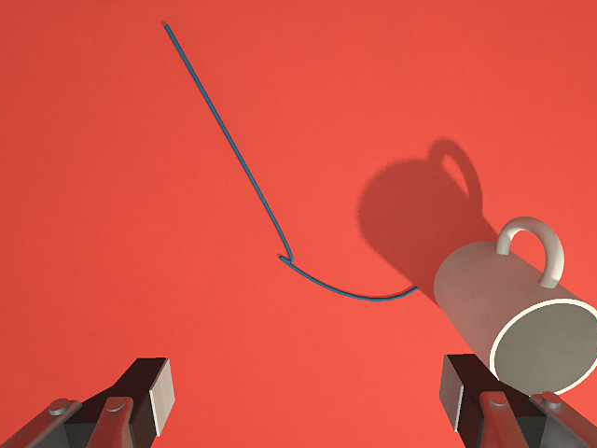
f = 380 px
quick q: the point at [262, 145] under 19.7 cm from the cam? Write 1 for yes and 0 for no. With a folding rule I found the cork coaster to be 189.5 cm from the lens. 0
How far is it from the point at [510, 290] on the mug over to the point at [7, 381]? About 41.4 cm
